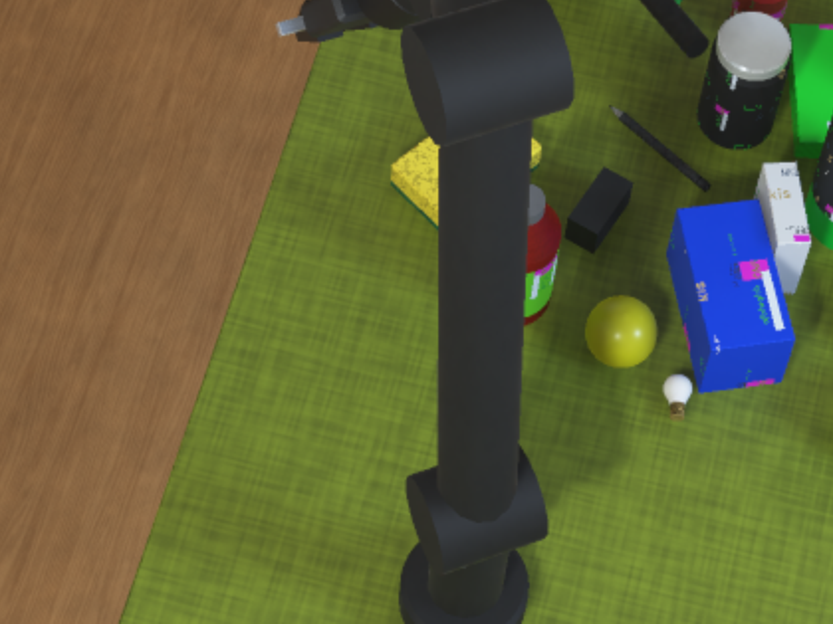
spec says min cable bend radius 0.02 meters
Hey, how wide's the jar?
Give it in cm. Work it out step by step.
Depth ≈ 236.8 cm
Endpoints: (707, 70), (780, 90)
Apparent span = √((780 − 707)² + (90 − 70)²) = 76 px
Focal length ≈ 2940 px
Physical span = depth × apparent span ÷ focal length = 236.8 × 76 ÷ 2940 = 6.1 cm
